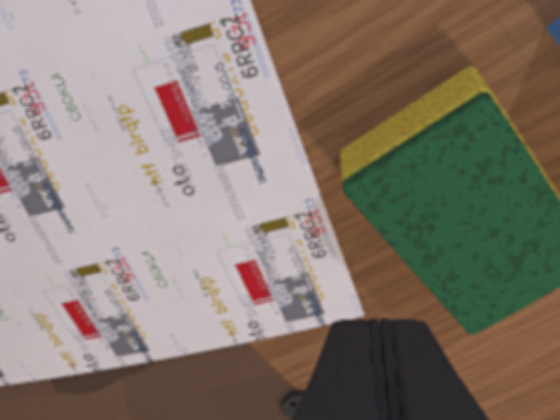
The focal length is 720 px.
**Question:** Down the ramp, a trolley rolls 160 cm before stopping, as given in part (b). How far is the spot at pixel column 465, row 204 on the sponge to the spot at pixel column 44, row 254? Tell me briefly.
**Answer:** approx 18 cm

